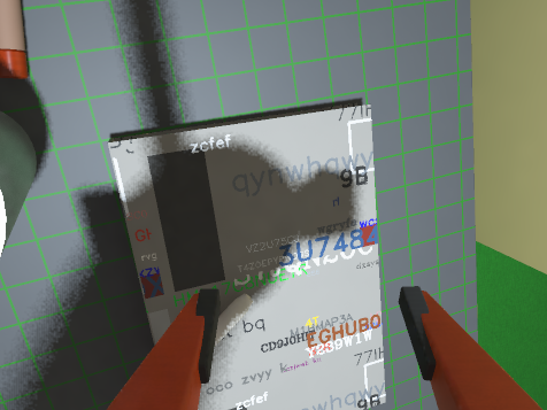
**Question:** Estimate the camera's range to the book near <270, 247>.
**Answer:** 10.6 inches

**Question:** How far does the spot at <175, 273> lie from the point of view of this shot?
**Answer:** 10.1 inches

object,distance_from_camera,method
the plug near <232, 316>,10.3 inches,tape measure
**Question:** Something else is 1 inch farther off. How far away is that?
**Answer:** 11.3 inches

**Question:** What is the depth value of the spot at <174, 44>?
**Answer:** 9.5 inches

